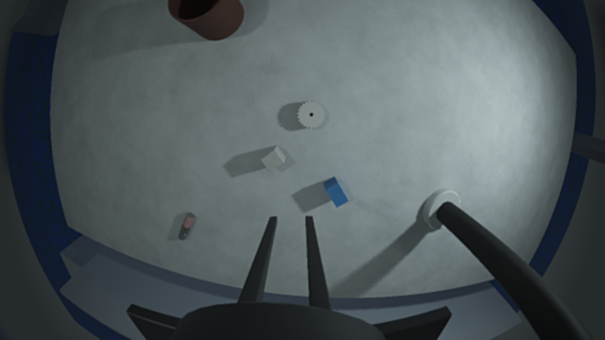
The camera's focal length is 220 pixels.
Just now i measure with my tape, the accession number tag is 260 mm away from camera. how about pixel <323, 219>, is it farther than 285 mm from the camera Yep.
